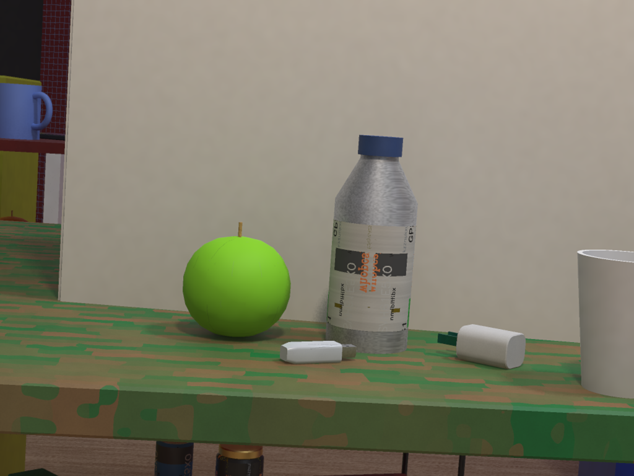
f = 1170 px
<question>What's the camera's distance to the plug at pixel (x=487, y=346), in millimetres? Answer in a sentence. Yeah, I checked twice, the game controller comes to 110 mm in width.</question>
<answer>In camera coordinates, the plug at pixel (x=487, y=346) has a depth of 761 mm.</answer>
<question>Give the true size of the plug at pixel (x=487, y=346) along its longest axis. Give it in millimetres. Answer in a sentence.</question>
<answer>The overall length of the plug at pixel (x=487, y=346) works out to 59 mm.</answer>
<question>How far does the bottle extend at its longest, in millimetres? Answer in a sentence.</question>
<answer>The overall length of the bottle works out to 145 mm.</answer>
